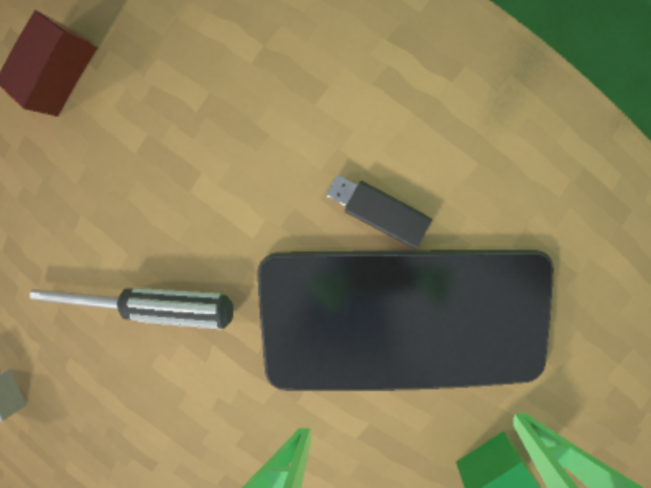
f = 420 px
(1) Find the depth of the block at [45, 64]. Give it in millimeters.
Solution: Around 192 mm.
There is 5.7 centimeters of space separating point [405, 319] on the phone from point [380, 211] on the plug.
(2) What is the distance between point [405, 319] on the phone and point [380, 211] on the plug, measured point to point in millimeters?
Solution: 57 mm.
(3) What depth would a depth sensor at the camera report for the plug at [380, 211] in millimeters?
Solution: Around 206 mm.
